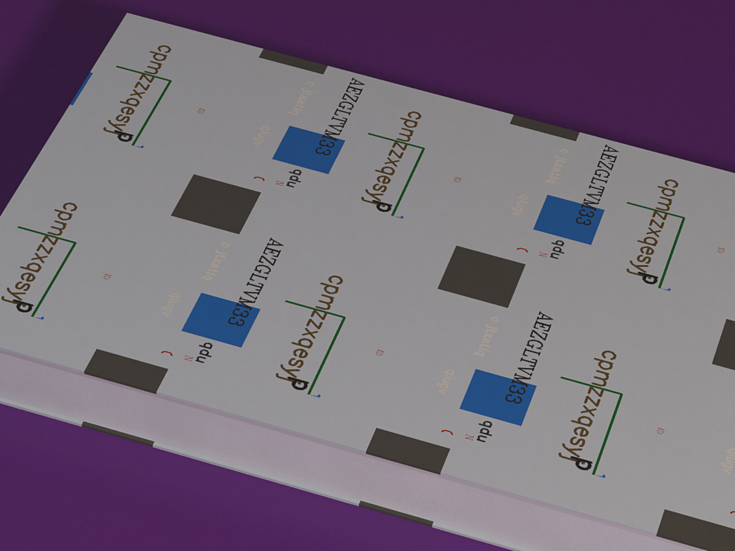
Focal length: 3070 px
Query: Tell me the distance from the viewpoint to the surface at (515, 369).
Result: The surface at (515, 369) has a depth from the camera of 36.5 inches.
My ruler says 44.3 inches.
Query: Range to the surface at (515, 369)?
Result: The distance between the lens and the surface at (515, 369) is 44.3 inches.
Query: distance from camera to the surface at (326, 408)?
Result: In camera coordinates, the surface at (326, 408) has a depth of 43.3 inches.
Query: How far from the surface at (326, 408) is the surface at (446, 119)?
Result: Going straight from the surface at (446, 119) to the surface at (326, 408) covers 6.9 inches.
